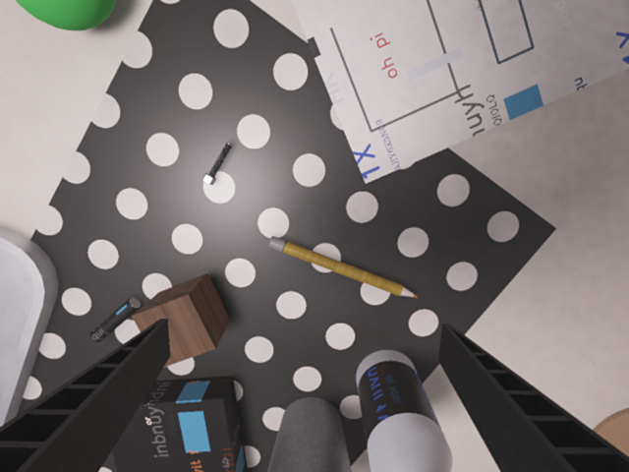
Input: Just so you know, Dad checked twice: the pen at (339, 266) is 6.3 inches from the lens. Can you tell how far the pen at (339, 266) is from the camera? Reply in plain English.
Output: It's 6.3 inches away.
